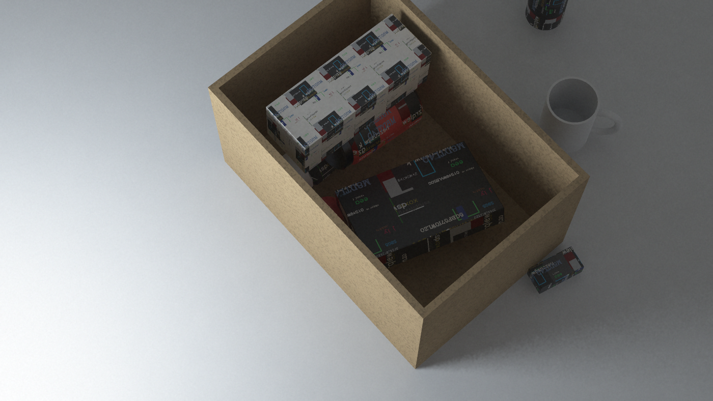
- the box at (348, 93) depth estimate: 1.6 m
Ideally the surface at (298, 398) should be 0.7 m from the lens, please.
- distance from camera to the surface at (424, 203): 1.7 m
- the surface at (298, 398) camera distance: 1.7 m
